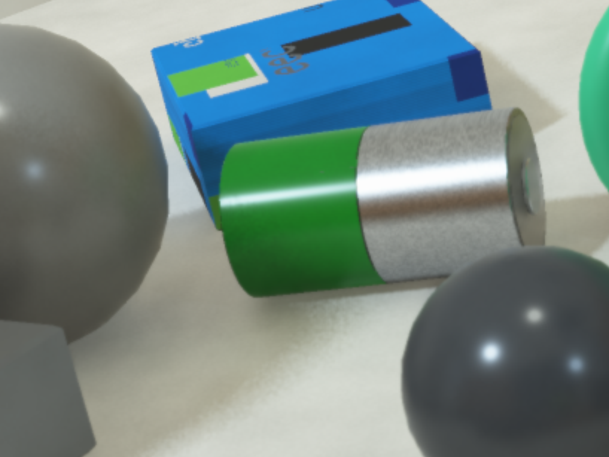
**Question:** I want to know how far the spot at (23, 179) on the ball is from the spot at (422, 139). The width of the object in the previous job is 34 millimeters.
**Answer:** 79 millimeters

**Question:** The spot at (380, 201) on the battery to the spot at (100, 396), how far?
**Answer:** 68 millimeters

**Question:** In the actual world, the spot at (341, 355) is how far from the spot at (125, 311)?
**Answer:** 67 millimeters

